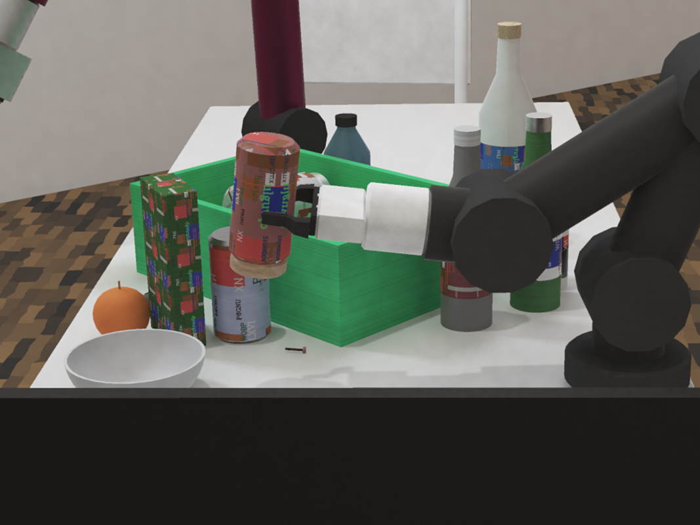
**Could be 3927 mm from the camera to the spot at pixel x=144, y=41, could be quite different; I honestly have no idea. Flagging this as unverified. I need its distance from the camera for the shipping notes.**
4429 mm.

